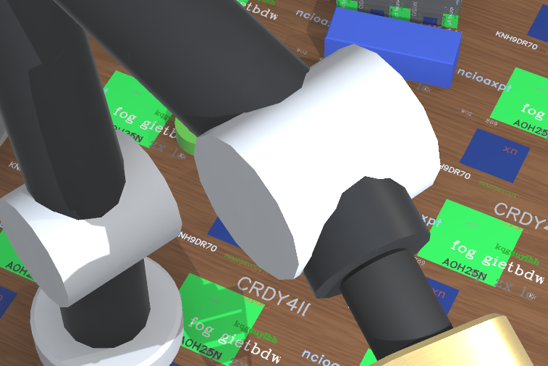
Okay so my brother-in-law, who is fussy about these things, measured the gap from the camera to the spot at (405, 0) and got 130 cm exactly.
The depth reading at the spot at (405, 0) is 130 cm.
